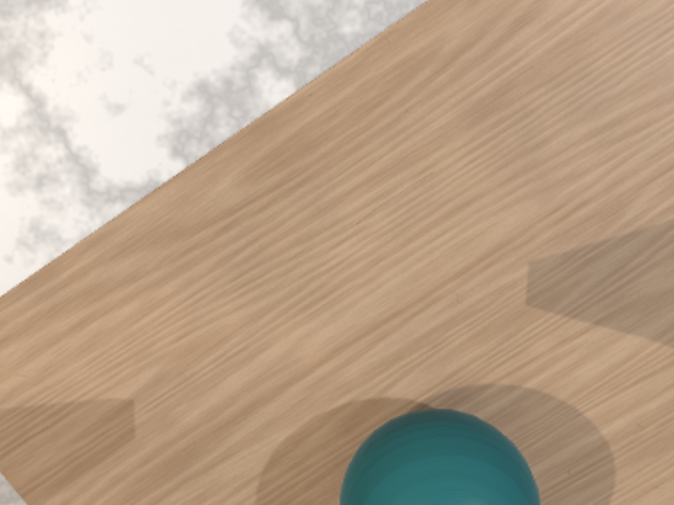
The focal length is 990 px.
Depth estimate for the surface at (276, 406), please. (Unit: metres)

Approximately 0.322 meters

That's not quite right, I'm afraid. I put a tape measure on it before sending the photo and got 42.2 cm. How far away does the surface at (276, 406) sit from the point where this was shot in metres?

0.422 meters

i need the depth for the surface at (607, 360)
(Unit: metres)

Approximately 0.42 meters

